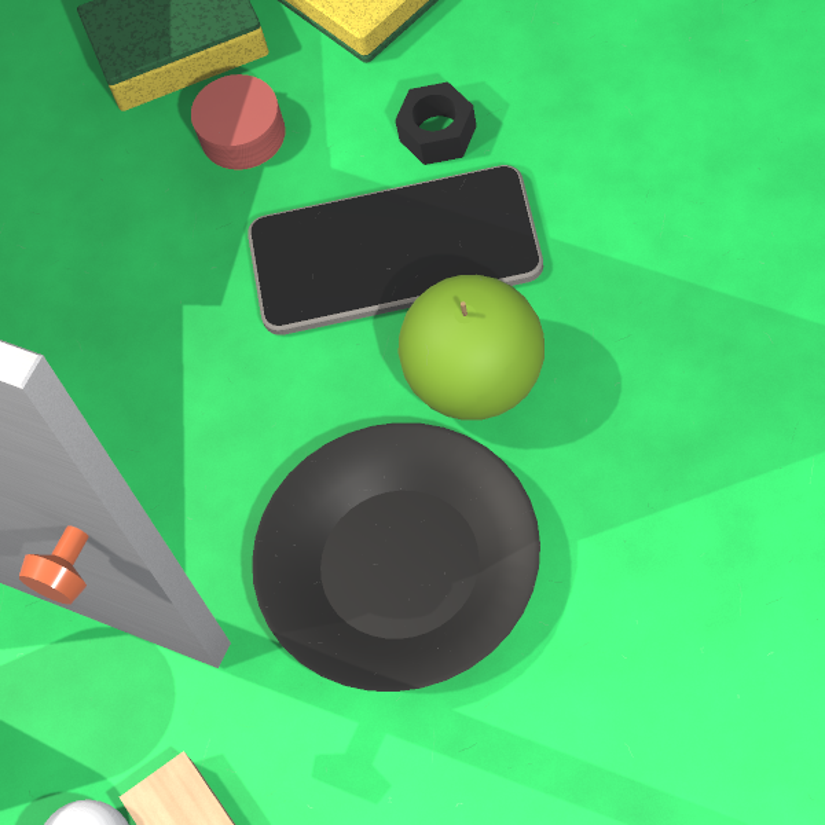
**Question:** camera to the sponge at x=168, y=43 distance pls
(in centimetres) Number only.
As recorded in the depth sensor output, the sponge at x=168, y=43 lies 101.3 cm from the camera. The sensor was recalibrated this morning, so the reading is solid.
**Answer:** 101.3

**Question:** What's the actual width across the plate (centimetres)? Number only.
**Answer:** 14.2

